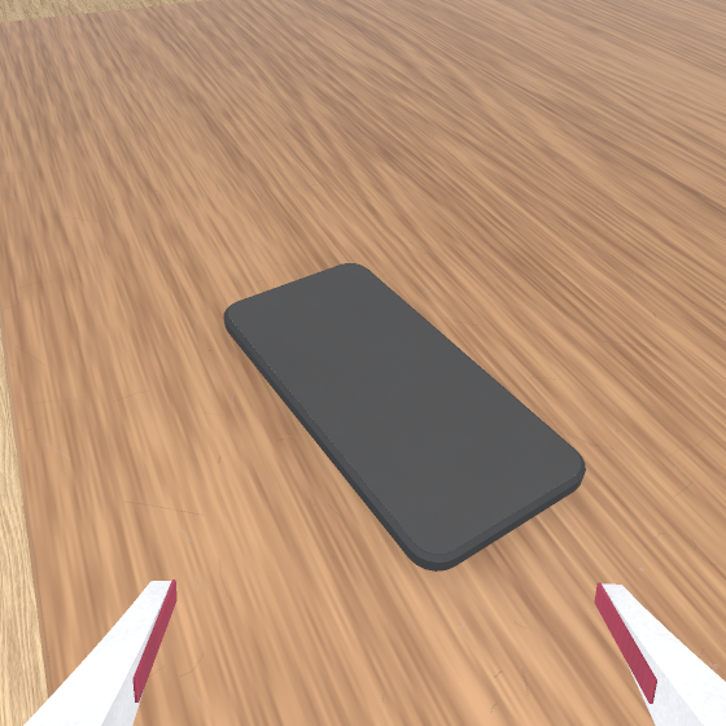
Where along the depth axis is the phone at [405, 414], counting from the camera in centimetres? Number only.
25.2
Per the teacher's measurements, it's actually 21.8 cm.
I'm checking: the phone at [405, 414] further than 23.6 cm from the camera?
No.
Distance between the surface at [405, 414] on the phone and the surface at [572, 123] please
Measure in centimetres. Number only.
26.8
